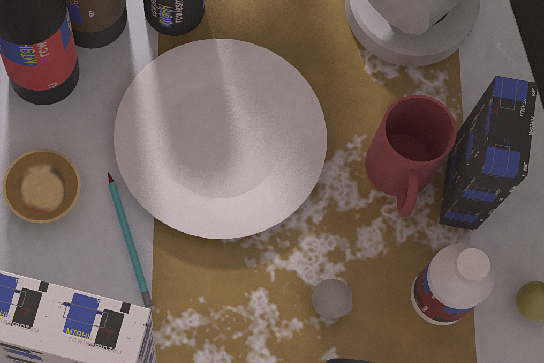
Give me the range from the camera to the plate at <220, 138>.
118.9 cm.
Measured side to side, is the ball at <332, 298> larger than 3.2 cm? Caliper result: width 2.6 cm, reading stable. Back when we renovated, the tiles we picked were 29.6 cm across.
No.
